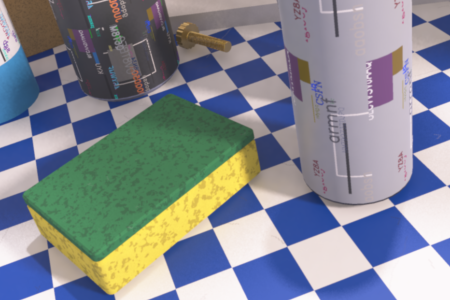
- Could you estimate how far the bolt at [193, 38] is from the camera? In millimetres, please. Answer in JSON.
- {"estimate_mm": 444}
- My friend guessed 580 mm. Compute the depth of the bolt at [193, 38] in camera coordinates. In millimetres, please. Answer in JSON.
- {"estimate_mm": 444}
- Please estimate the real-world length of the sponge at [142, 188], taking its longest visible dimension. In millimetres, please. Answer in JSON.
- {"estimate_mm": 108}
